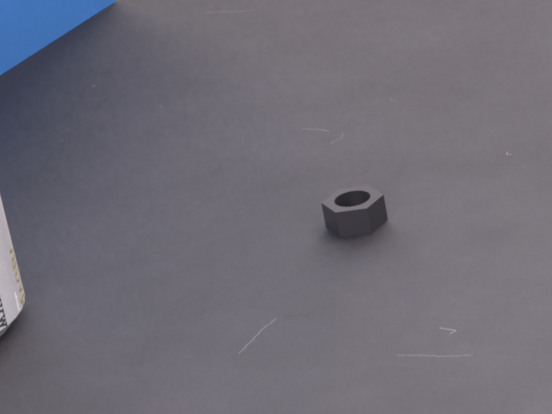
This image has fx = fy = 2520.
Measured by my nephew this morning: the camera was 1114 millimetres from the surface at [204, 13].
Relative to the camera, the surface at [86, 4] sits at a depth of 1133 millimetres.
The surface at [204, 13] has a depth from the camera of 1114 millimetres.
